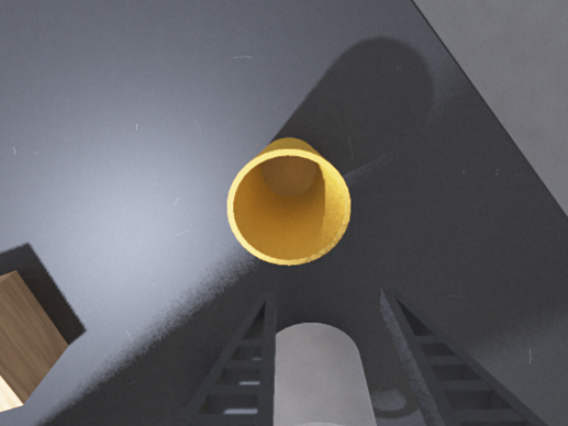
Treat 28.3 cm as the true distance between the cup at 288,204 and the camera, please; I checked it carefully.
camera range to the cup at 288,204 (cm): 28.3
